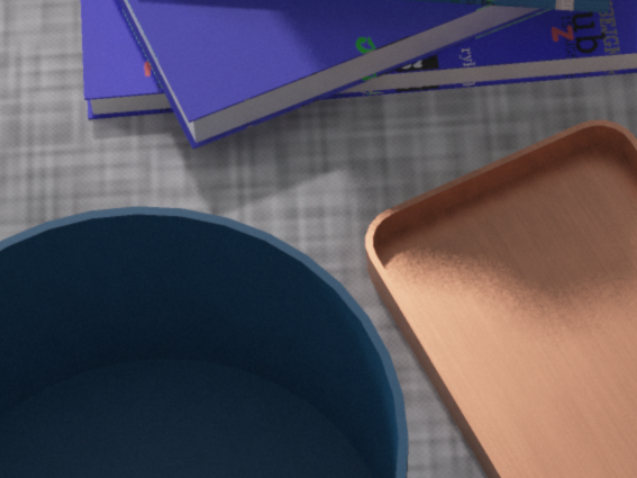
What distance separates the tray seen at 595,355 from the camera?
94.8 centimetres
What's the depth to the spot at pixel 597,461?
92.7 centimetres
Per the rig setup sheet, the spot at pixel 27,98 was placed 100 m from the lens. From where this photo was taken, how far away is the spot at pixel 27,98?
I think there's been a mix-up: it looks like 101.7 centimetres, not 100 m.
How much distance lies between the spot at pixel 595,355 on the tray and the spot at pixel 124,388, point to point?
16.3 centimetres
